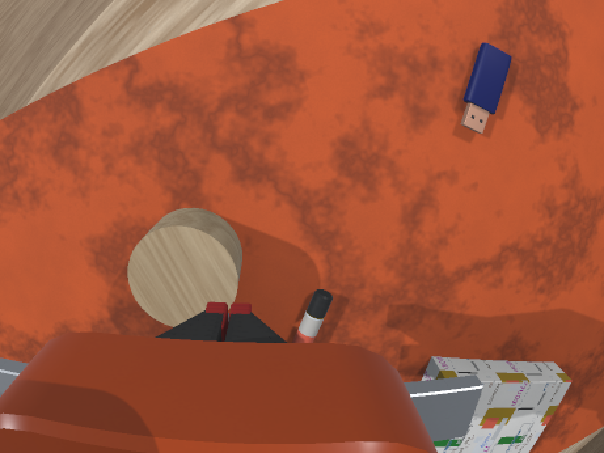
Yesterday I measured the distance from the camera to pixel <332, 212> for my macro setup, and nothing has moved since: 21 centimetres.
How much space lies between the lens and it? From what you told me, 21 centimetres.
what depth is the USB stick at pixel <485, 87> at It's 18.9 centimetres away.
